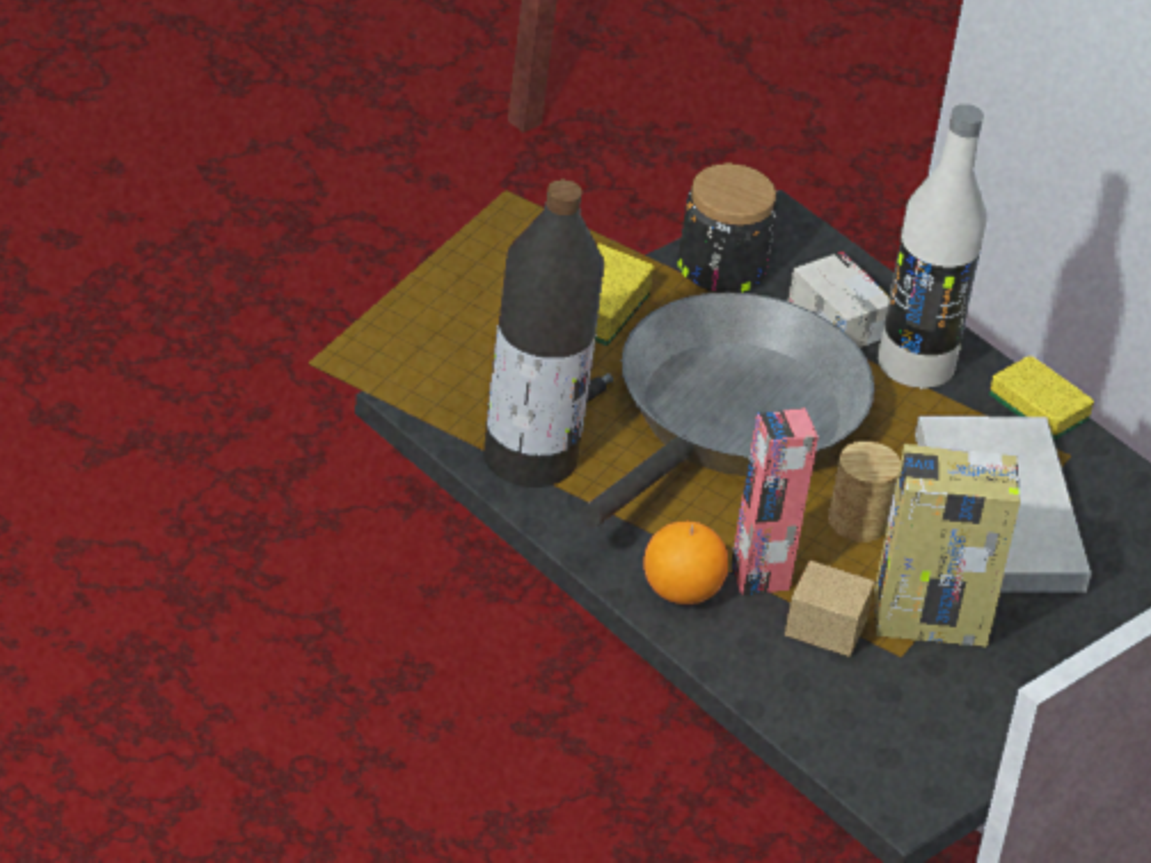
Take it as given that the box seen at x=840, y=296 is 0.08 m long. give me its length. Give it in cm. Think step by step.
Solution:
True size ≈ 8.0 cm (your figure)
No estimate is needed, so the answer is 8.0 cm.
